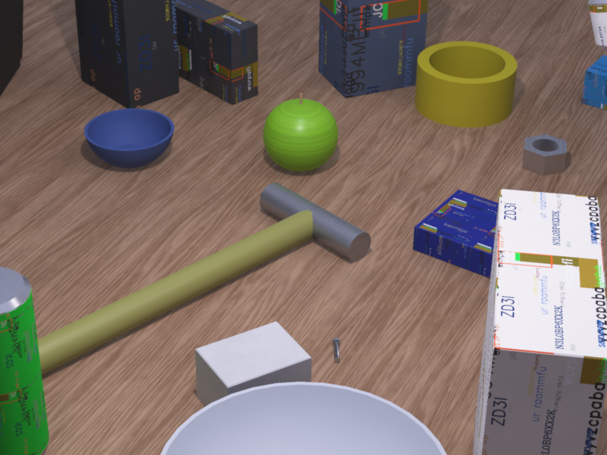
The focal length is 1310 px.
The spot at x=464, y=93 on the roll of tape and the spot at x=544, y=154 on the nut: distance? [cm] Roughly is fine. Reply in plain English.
Looks like 11 cm.
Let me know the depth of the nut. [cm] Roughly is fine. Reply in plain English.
The nut sits about 121 cm away.
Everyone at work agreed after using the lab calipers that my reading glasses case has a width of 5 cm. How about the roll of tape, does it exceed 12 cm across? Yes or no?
No
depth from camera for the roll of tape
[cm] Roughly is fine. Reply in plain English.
The camera is 128 cm from the roll of tape.
